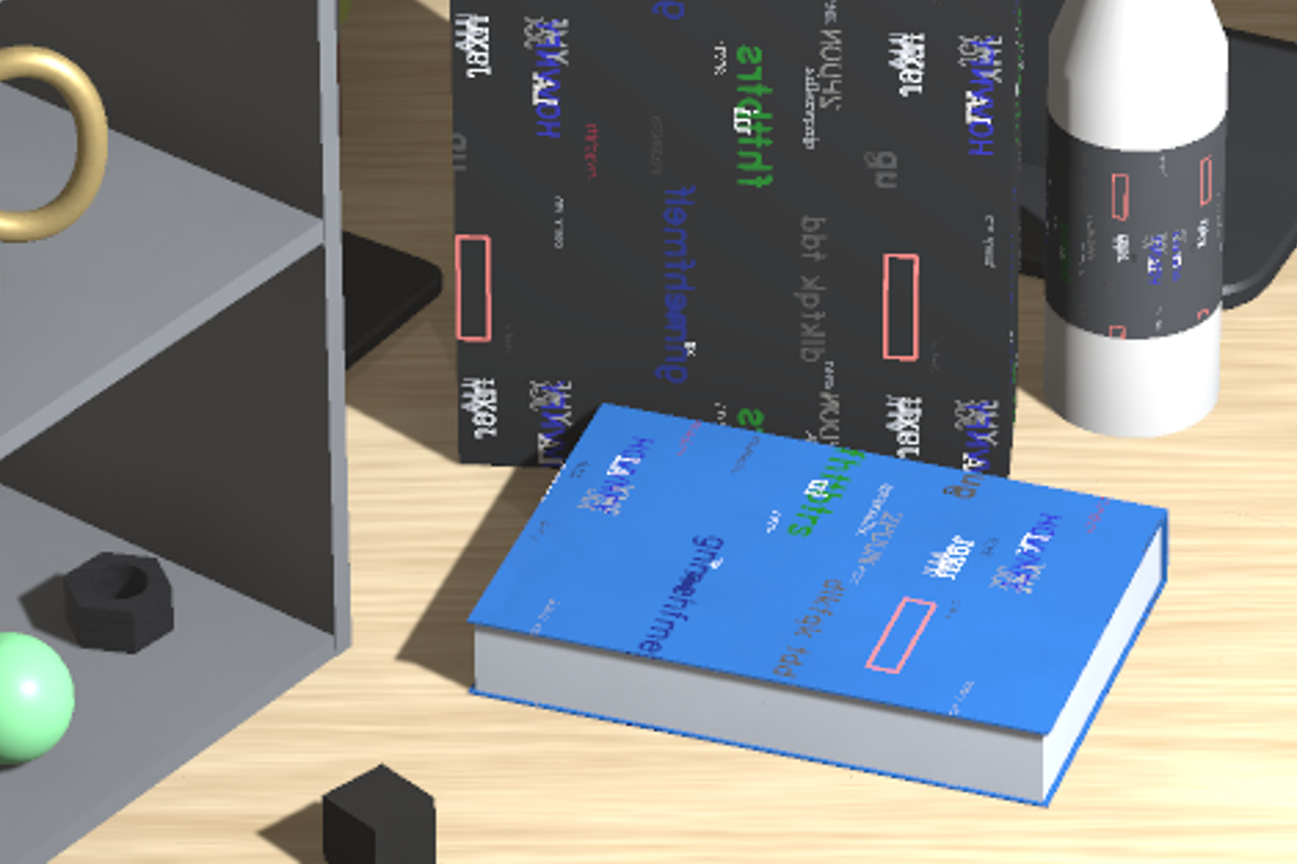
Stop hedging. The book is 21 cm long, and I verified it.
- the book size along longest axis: 21 cm
